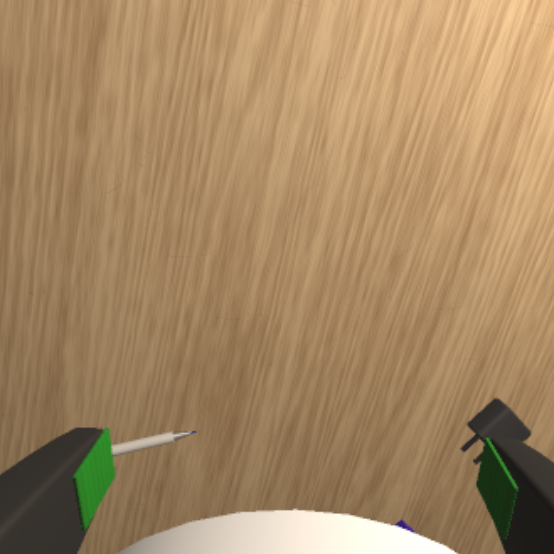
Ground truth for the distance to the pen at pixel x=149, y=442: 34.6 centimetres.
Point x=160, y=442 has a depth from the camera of 34.7 centimetres.
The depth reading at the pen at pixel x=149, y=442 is 34.6 centimetres.
